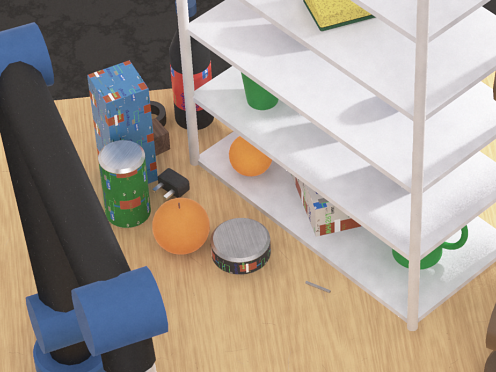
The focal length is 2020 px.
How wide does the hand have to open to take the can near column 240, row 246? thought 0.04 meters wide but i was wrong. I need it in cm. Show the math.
Distance from the camera ≈ 285.5 cm
Edges: (210, 246), (270, 246)
Size in the image = 270 - 210 = 60 px
Real size = distance from the camera × size in the image / focal length = 285.5 × 60 / 2020 = 8.5 cm
